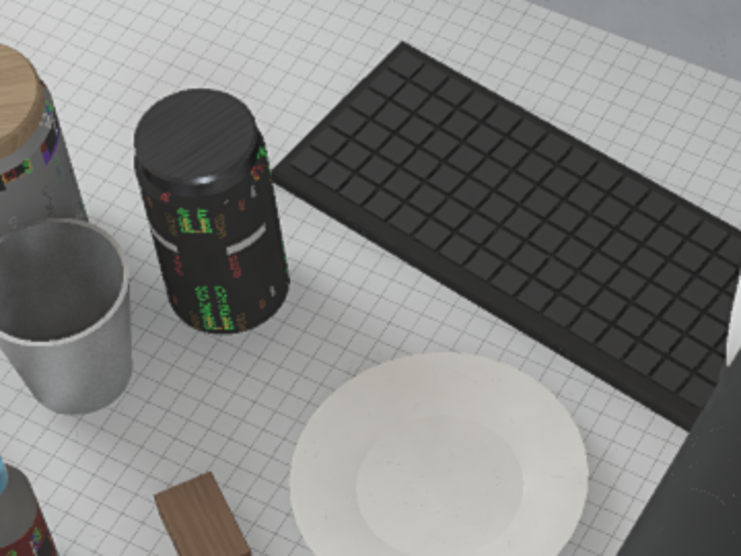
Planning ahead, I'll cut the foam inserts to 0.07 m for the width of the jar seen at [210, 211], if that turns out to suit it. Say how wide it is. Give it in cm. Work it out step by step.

Depth ≈ 124.7 cm
Edge pixels: (151, 226), (274, 195)
Size in the image = √((274 - 151)² + (226 - 195)²) = 127 px
Focal length ≈ 2270 px
Real size = depth · size in the image / focal length = 124.7 · 127 / 2270 = 7.0 cm
